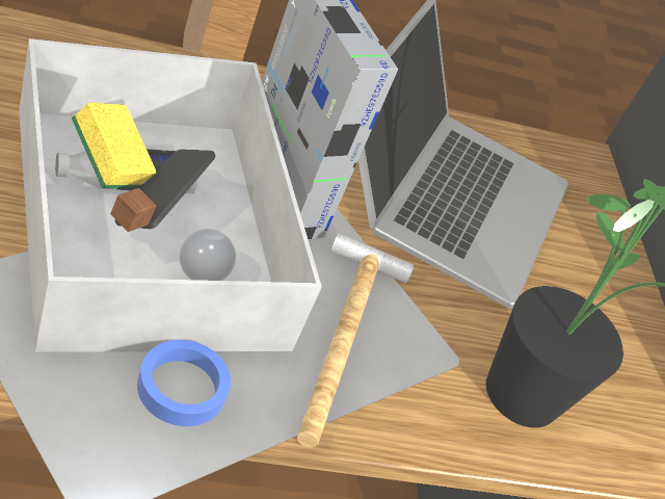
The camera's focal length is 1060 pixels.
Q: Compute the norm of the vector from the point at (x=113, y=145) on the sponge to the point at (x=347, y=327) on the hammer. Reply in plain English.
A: Straight-line distance, the point at (x=113, y=145) on the sponge to the point at (x=347, y=327) on the hammer: 0.36 m.
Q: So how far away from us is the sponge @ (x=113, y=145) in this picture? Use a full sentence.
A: The range from the camera to the sponge @ (x=113, y=145) is 1.28 m.
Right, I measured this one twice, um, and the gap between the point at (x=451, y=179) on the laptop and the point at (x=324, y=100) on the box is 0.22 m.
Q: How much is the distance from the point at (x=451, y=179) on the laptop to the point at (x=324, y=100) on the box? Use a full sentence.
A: A straight line from the point at (x=451, y=179) on the laptop to the point at (x=324, y=100) on the box would be 0.22 m long.
